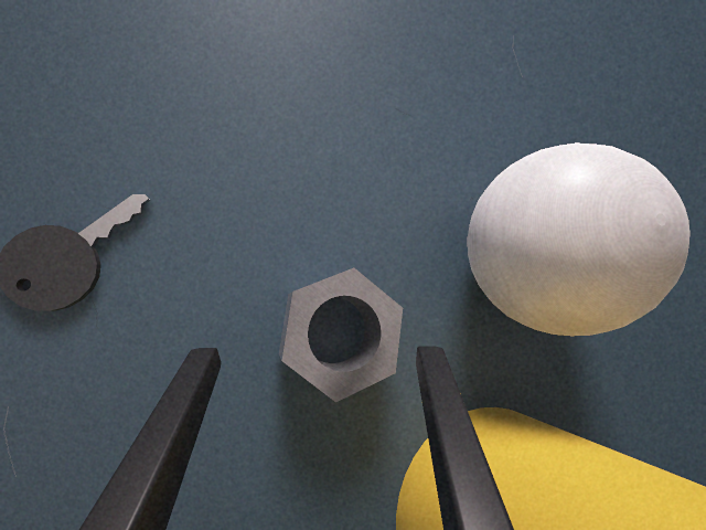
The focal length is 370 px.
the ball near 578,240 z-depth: 0.1 m.
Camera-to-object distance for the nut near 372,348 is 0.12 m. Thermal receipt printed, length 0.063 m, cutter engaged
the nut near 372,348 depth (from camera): 0.12 m.
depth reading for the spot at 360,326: 0.13 m.
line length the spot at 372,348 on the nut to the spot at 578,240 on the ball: 0.07 m.
